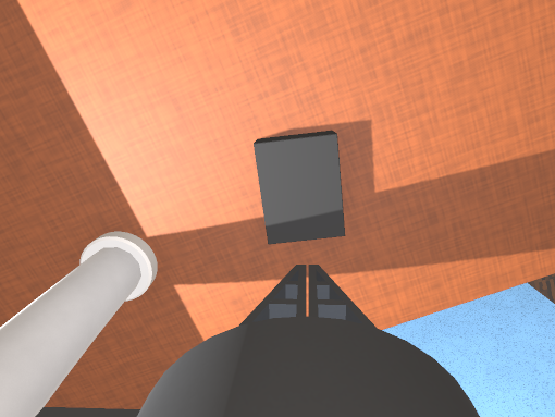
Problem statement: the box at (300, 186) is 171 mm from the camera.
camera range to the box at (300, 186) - 171 mm
